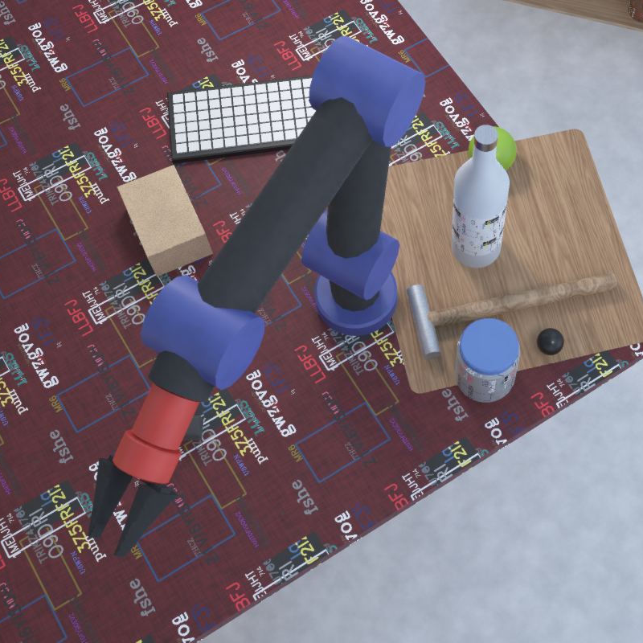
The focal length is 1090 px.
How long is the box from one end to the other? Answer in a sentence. It's about 14 centimetres long.
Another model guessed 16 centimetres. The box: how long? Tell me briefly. Estimated 14 centimetres.
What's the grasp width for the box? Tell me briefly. Just about 9 centimetres.
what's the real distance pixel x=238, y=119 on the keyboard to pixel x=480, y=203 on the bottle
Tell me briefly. Around 48 centimetres, point to point.
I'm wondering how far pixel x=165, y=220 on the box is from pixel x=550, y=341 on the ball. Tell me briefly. Looks like 59 centimetres.
